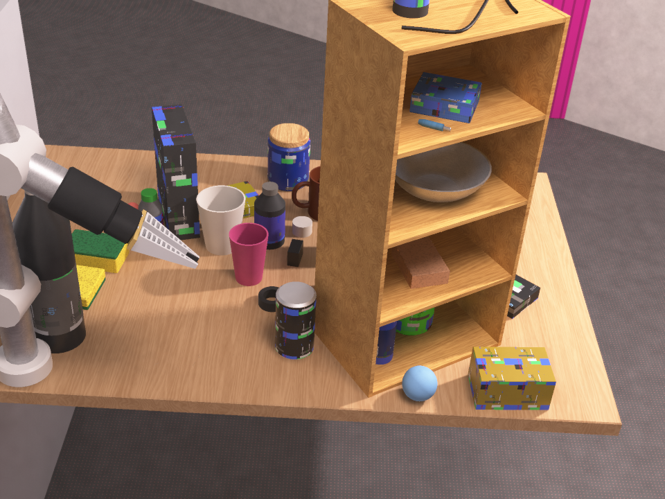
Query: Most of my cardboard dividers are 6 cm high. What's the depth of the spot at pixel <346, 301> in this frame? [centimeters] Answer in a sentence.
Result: The distance between the lens and the spot at pixel <346, 301> is 147 cm.
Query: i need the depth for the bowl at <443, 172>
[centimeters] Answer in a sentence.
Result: The camera sees the bowl at <443, 172> at a depth of 148 cm.
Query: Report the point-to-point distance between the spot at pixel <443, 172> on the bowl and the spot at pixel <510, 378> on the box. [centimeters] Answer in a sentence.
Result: From the spot at pixel <443, 172> on the bowl to the spot at pixel <510, 378> on the box it is 34 cm.
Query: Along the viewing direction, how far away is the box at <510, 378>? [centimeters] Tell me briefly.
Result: The scene depth at the box at <510, 378> is 146 cm.
